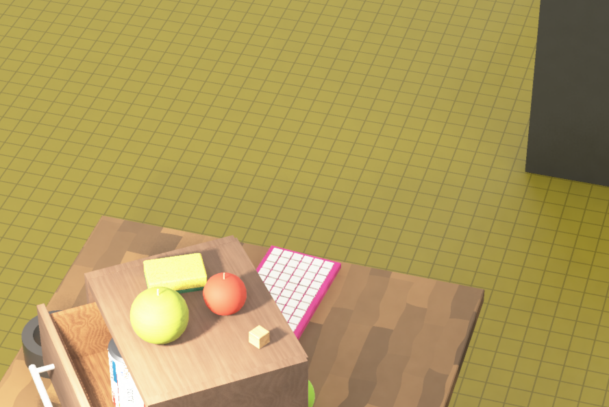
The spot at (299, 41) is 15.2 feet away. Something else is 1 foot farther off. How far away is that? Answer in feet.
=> 16.2
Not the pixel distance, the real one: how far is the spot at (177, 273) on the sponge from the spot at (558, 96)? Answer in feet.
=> 5.6
